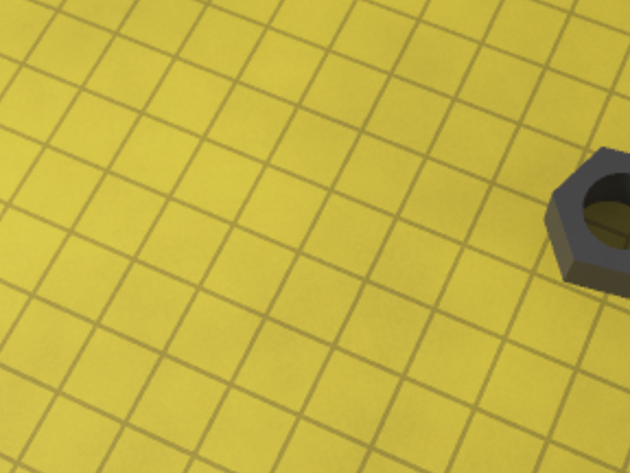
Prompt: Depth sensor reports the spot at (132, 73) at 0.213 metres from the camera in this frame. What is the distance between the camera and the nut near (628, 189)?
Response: 0.181 metres

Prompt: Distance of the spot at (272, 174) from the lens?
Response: 0.199 metres

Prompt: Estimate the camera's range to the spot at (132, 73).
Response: 0.213 metres

